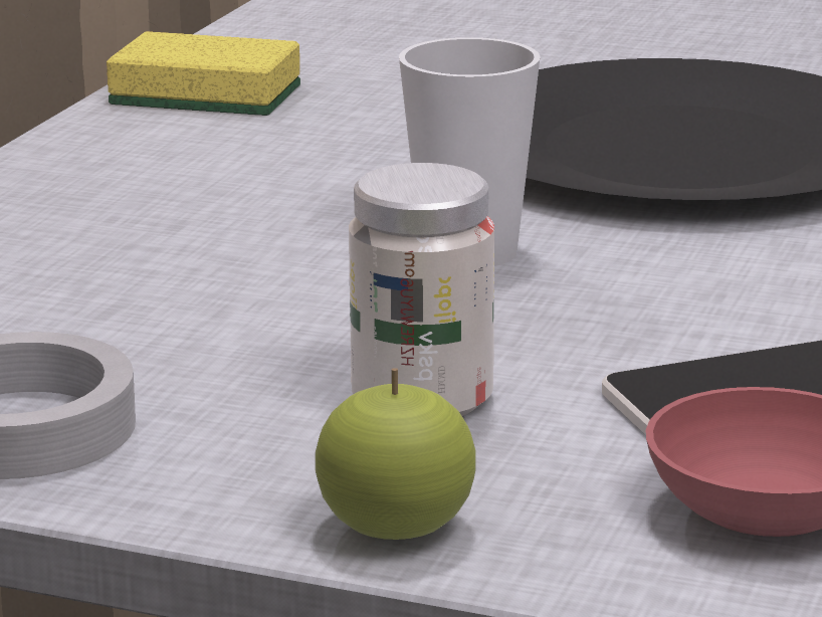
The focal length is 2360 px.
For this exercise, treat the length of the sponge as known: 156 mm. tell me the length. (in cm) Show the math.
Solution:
True span = 15.6 cm (your figure)
So the length is 15.6 cm.
